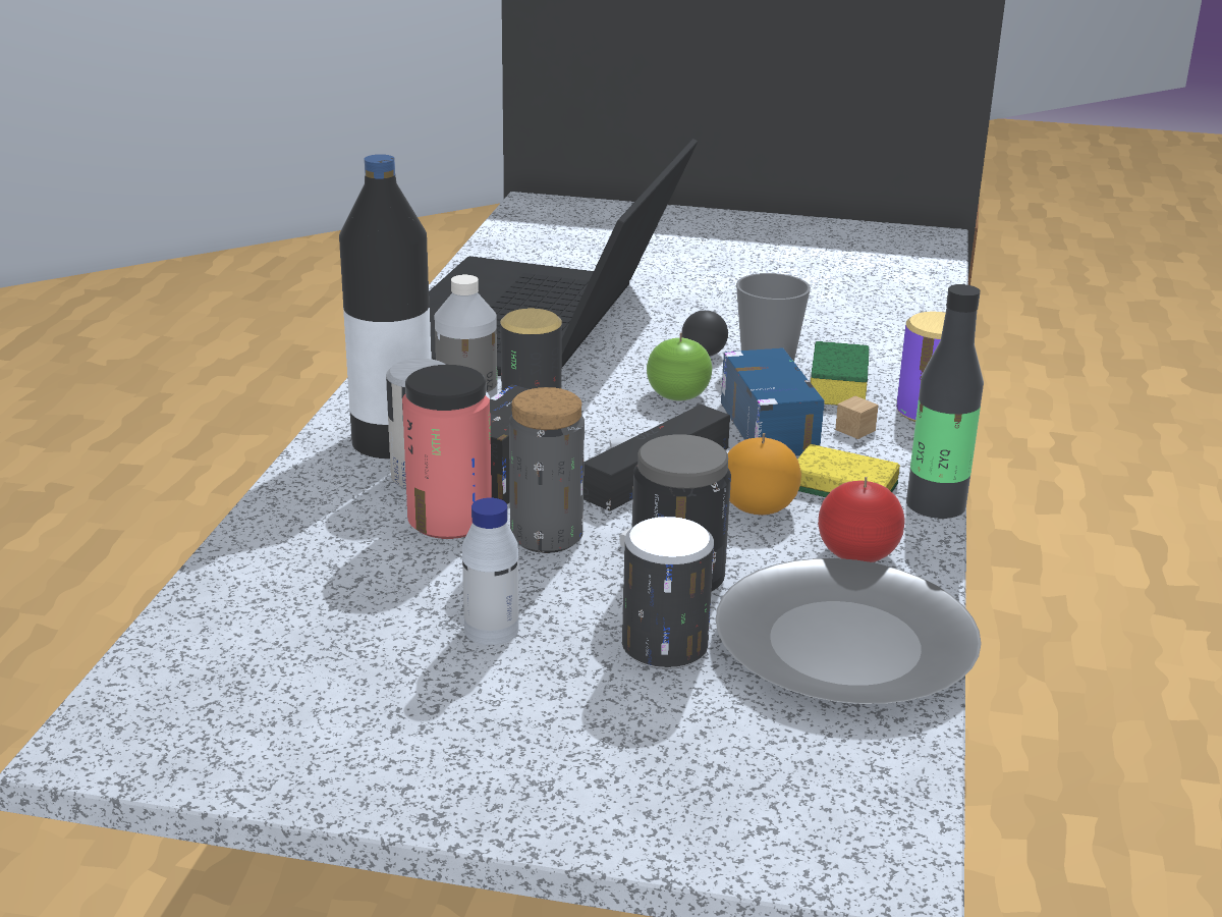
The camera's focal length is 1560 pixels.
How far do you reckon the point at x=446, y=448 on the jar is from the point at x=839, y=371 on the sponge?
Approximately 0.54 m.
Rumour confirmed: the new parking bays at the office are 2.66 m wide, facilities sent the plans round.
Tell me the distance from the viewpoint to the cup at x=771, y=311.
Approximately 1.81 m.
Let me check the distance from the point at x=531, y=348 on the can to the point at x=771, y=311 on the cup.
Approximately 0.31 m.
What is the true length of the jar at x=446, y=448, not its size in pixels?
Approximately 0.16 m.
